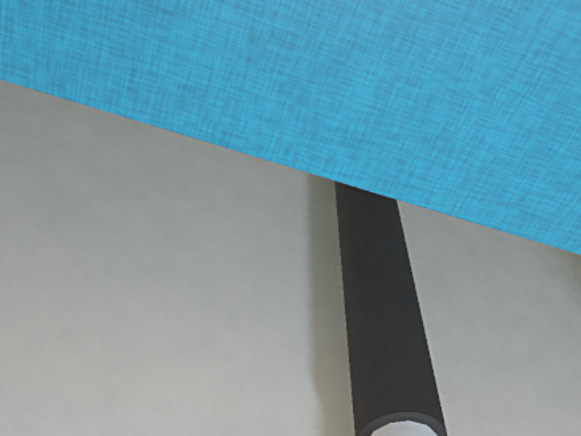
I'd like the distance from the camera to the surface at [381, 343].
0.712 m
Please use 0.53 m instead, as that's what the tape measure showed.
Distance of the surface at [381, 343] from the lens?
0.53 m
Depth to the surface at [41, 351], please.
0.491 m
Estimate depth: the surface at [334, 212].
0.775 m
